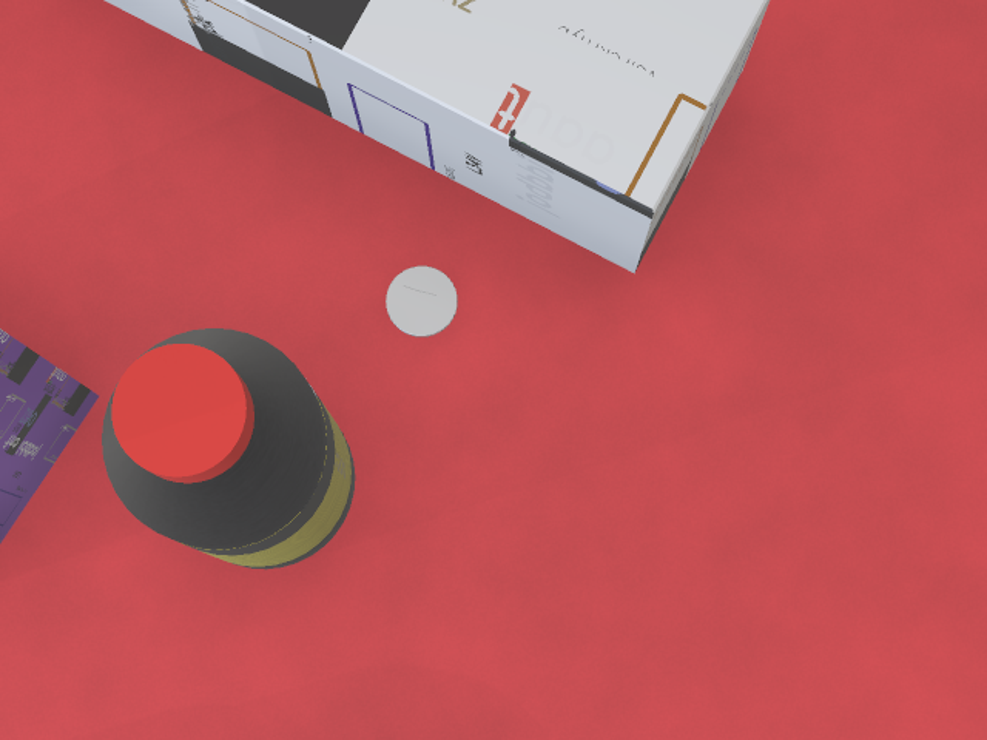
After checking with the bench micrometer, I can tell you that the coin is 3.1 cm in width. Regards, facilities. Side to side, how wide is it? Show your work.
Physical size ≈ 3.1 cm (from the question)
There's nothing to calculate: the width is 3.1 cm.
